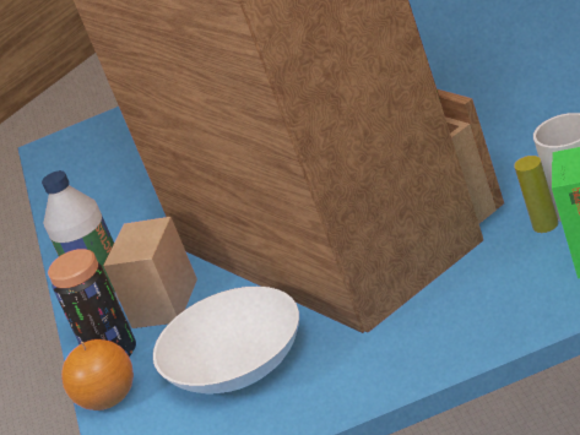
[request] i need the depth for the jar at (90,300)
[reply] 1.88 meters from the camera.
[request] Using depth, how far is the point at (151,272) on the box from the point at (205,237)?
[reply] It's about 0.11 meters.
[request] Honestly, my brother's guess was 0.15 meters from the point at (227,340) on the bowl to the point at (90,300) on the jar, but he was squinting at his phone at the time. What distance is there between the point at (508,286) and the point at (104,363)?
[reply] Roughly 0.44 meters.
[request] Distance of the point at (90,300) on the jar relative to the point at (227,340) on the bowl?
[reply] Close to 0.16 meters.
